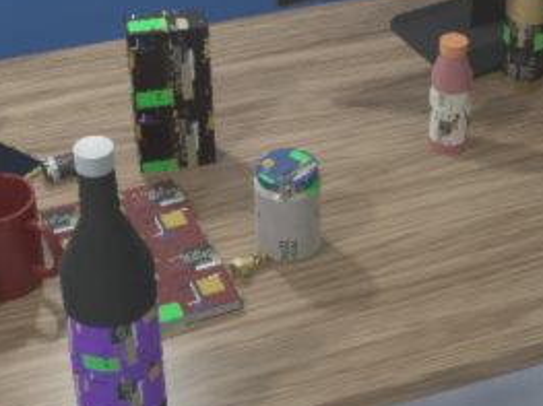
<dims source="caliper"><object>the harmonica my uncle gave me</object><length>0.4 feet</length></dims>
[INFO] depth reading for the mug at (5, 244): 4.5 feet
